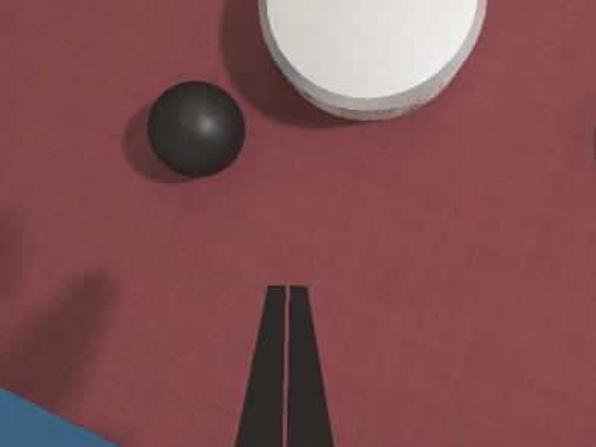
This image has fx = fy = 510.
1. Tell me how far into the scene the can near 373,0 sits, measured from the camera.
0.183 meters
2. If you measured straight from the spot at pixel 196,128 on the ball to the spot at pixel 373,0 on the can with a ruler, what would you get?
0.081 meters
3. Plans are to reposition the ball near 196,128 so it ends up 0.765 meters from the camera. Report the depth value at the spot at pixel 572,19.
0.206 meters
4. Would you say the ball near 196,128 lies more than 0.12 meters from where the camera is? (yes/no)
yes
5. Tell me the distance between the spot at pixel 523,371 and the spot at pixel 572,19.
0.148 meters
